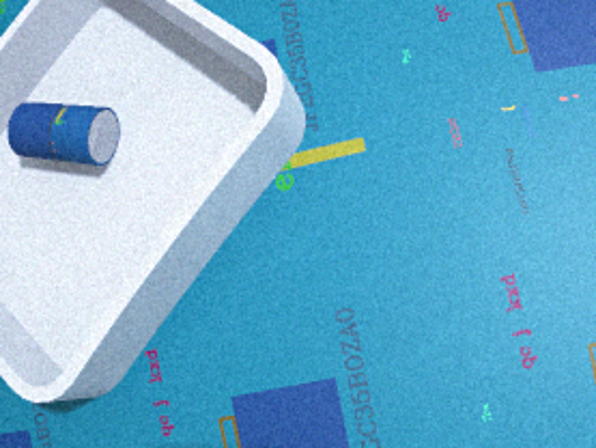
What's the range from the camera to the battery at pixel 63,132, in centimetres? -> Approximately 32.4 cm
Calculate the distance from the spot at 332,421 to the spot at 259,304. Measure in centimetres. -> Approximately 7 cm
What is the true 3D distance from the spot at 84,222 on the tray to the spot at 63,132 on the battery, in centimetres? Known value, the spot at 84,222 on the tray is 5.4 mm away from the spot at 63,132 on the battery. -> It looks closer to 5.4 cm, so I'd double-check that 5.4 mm.
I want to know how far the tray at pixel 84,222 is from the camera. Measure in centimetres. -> Approximately 34.6 cm
